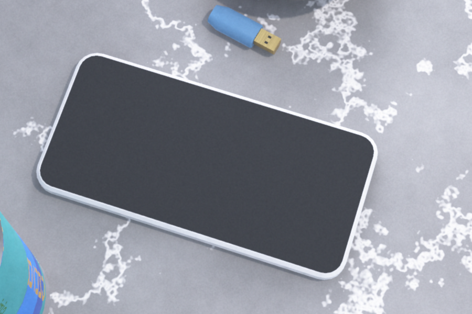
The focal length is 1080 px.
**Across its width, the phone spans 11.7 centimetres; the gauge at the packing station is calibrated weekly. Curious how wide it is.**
11.7 centimetres.

